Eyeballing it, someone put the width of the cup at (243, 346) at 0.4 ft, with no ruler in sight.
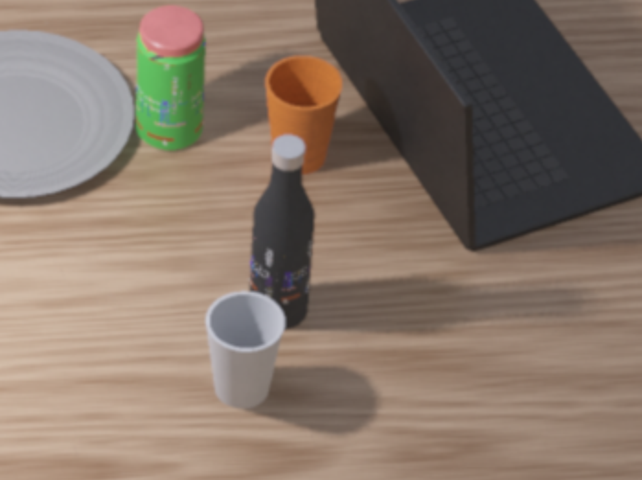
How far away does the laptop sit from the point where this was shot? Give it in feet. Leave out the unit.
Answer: 10.6
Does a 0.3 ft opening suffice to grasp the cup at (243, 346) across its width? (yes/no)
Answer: Yes.
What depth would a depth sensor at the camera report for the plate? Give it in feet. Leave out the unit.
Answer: 10.5
